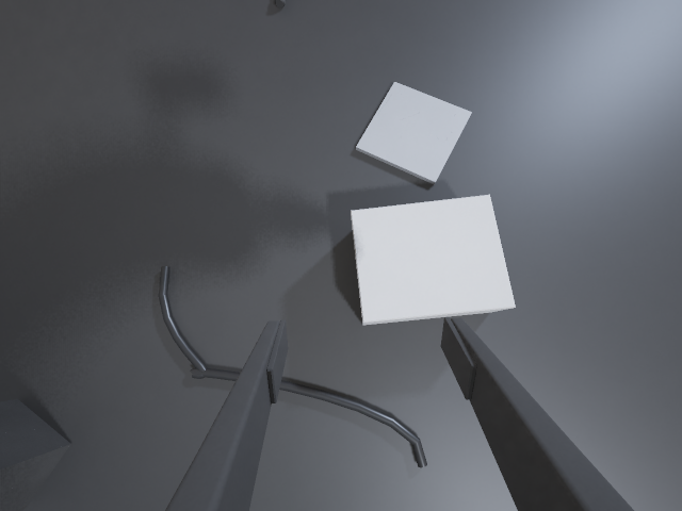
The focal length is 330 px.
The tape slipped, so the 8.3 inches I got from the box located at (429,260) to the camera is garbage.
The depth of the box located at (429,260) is 8.6 inches.
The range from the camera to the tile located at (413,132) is 11.3 inches.
